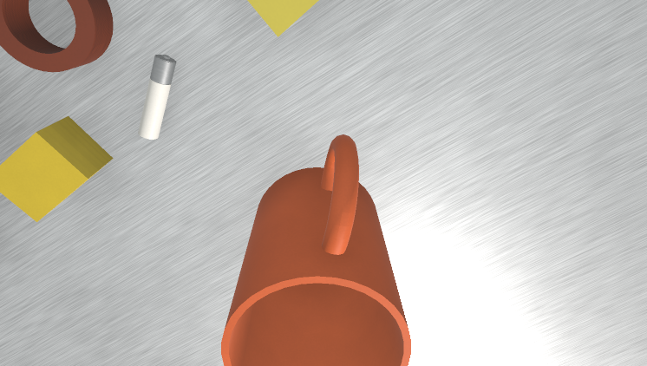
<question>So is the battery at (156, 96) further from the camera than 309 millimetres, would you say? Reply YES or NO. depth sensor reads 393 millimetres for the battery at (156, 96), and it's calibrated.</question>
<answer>YES</answer>
